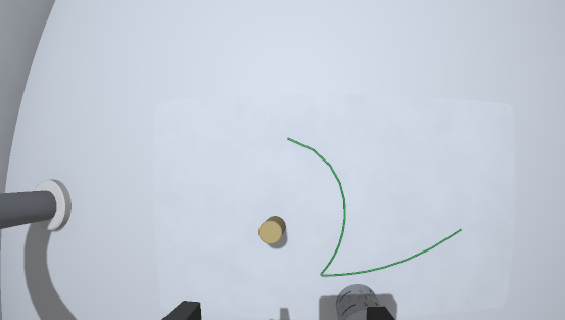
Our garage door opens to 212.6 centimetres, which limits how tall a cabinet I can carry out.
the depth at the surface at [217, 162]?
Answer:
around 50.4 centimetres
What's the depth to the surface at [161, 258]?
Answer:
around 50.5 centimetres
